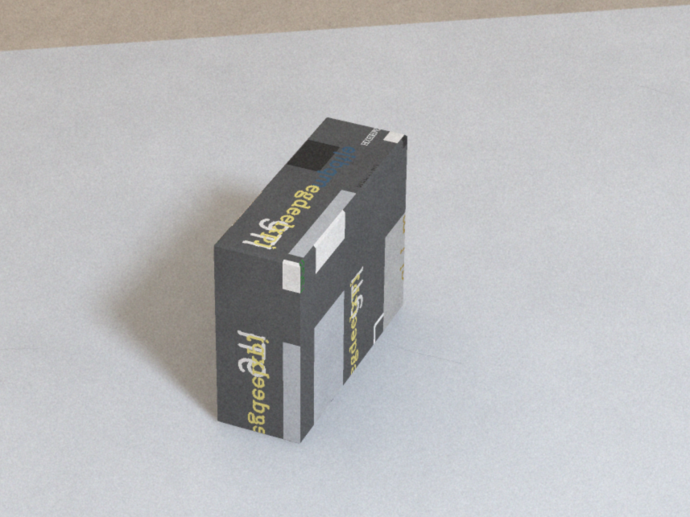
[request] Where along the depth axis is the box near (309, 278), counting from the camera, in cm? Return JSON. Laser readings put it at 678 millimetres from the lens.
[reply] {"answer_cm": 67.8}
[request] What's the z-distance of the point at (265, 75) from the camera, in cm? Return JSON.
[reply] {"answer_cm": 87.3}
